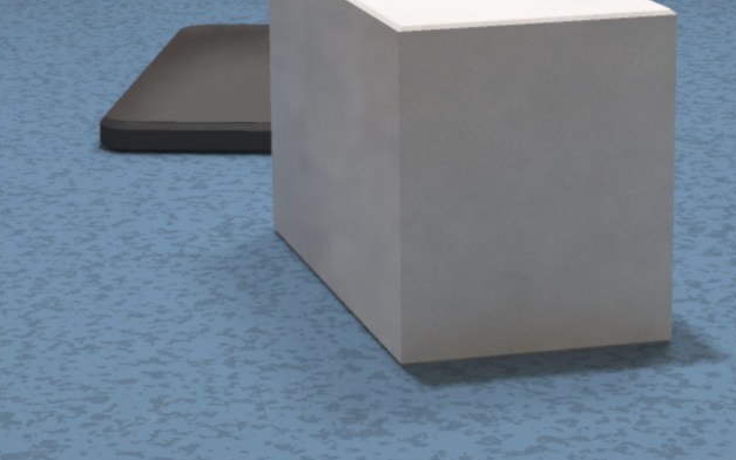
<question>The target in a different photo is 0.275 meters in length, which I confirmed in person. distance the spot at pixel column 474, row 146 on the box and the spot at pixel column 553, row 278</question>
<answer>0.03 meters</answer>
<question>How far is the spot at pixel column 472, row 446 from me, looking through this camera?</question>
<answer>0.424 meters</answer>
